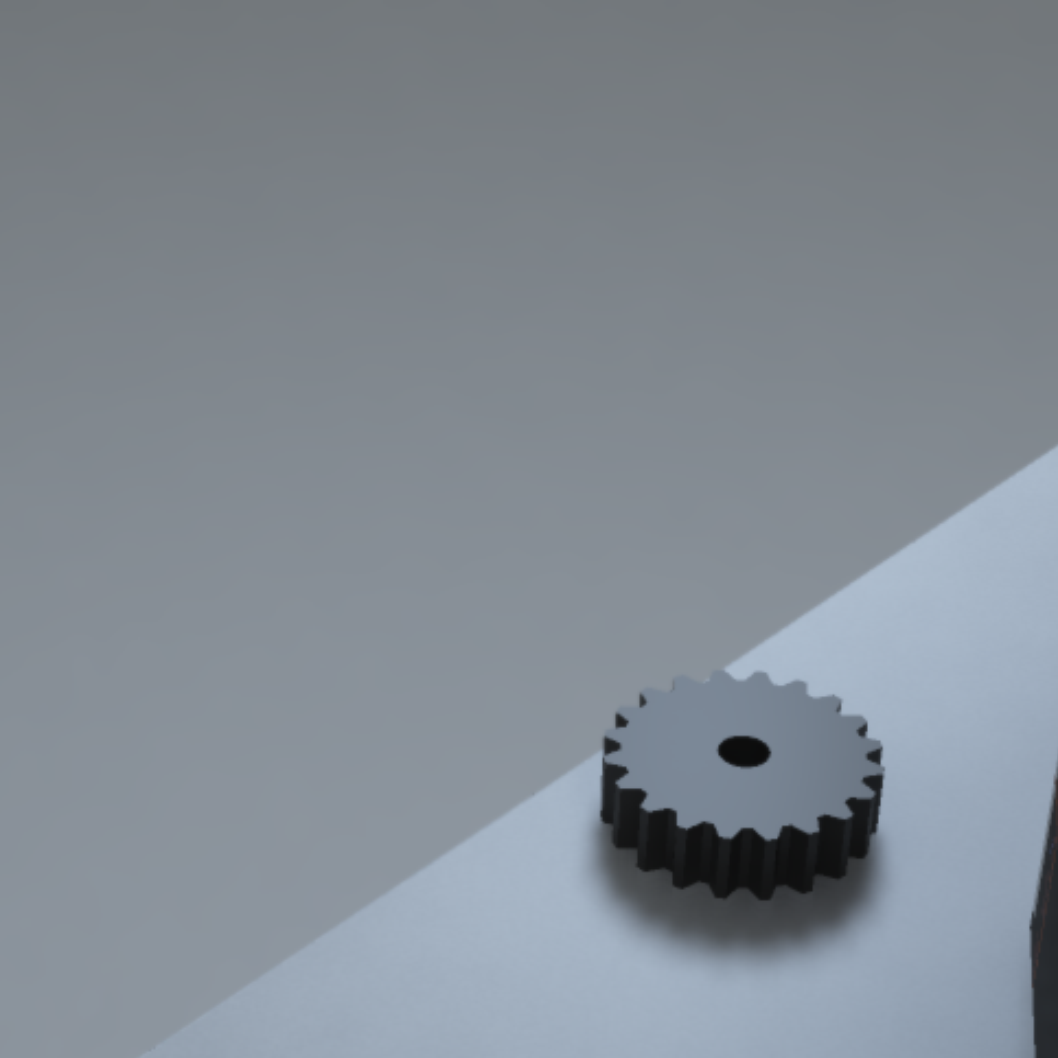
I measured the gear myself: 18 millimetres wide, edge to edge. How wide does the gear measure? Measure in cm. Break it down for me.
True span ≈ 1.8 cm (given)
So the width is 1.8 cm.
